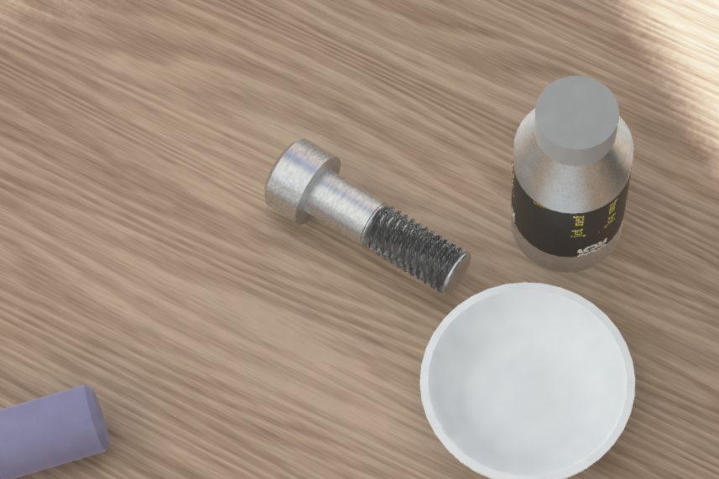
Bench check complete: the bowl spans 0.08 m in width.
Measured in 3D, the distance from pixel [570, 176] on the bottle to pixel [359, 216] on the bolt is 0.094 m.
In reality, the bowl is 0.08 m wide.
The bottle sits 0.688 m from the camera.
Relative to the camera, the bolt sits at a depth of 0.738 m.
